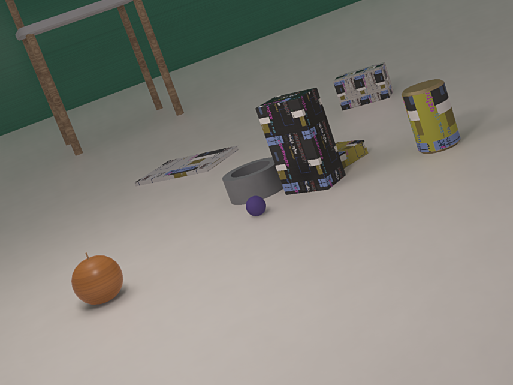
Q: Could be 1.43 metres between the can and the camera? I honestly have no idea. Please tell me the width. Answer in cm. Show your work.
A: Distance from the camera ~ 132.0 cm
Edge pixels: (409, 123), (452, 110)
Apparent size = sqrt((452 - 409)**2 + (123 - 110)**2) = 45 px
Focal length ~ 790 px
True size = distance from the camera * apparent size / focal length = 132.0 * 45 / 790 = 7.5 cm
